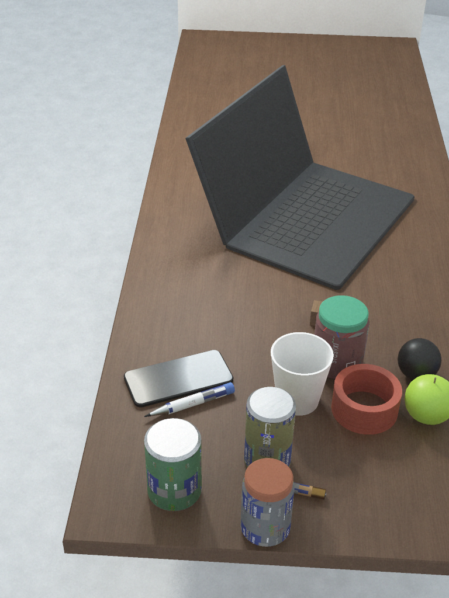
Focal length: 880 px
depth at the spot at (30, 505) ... 204 cm
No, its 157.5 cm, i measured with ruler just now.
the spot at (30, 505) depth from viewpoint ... 157.5 cm
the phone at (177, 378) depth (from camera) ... 105.7 cm
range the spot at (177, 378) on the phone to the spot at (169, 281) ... 19.5 cm
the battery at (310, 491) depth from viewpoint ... 92.6 cm
